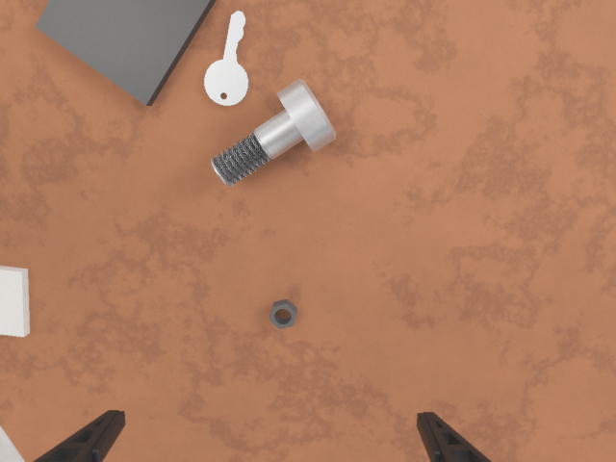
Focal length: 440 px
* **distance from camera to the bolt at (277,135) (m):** 0.23
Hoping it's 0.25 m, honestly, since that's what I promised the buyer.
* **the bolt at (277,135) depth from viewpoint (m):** 0.23
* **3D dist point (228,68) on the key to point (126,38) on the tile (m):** 0.06
